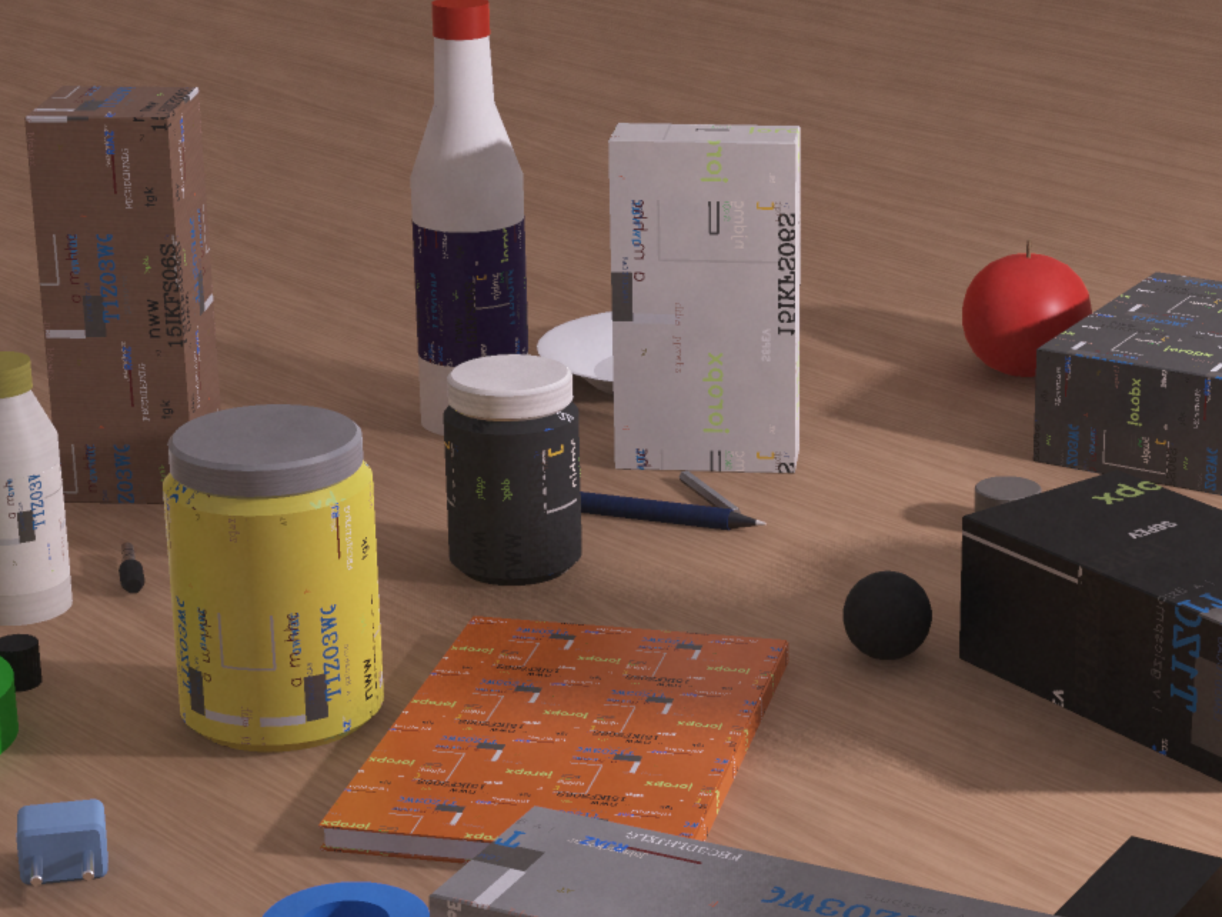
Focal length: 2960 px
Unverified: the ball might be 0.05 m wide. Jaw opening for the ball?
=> roughly 0.04 m
